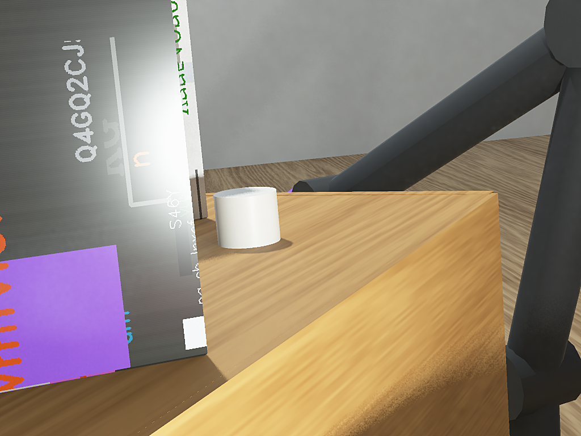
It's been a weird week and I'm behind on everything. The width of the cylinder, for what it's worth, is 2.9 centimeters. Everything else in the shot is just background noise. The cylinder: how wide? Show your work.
Real size ≈ 2.9 cm, as given
So the width is 2.9 cm.
